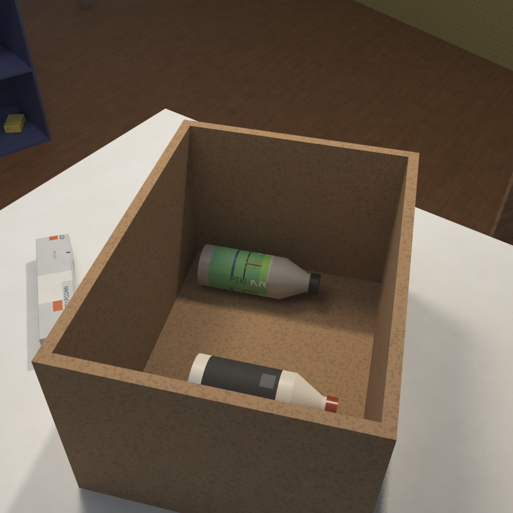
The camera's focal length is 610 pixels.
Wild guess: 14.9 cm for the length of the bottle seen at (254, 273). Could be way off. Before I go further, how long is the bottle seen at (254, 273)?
I'd say 16.7 cm.

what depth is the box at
I'd estimate 83.3 cm.

